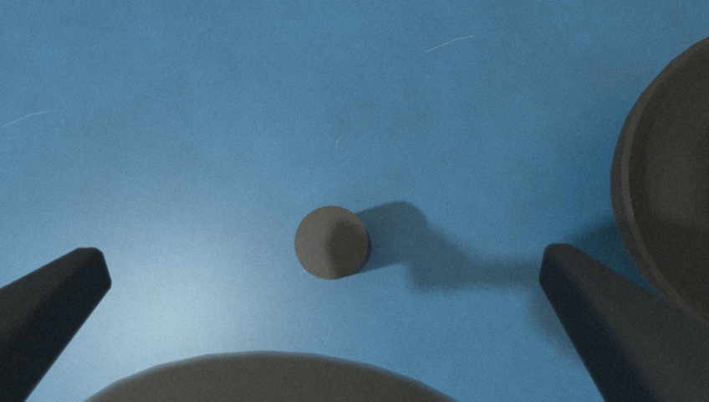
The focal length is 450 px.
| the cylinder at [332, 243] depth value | 19.5 cm. |
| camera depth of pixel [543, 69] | 25.3 cm. |
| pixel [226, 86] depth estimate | 26.5 cm. |
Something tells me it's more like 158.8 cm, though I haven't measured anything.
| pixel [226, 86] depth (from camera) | 26.5 cm. |
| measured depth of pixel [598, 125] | 24.6 cm. |
